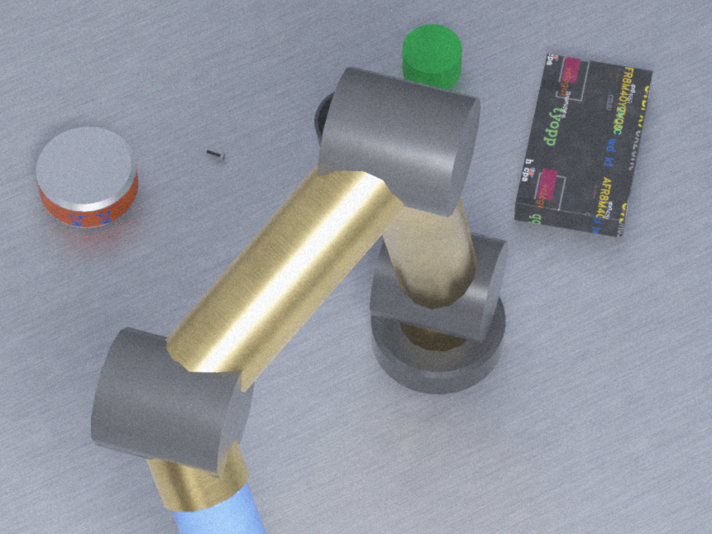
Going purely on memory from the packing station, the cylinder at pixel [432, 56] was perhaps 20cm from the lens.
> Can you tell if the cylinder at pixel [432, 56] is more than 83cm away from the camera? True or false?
true
